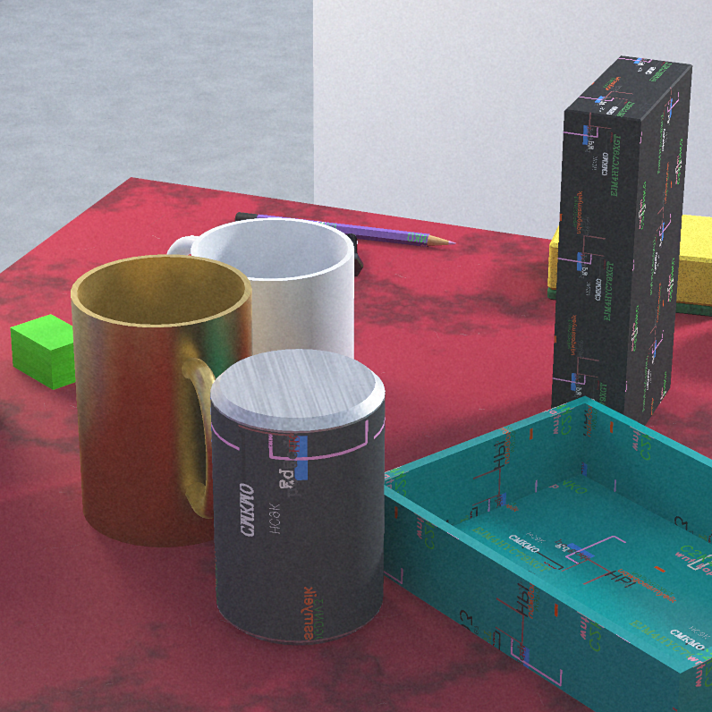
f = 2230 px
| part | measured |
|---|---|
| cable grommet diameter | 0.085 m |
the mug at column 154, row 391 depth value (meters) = 1.003
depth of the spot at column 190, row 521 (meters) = 1.034
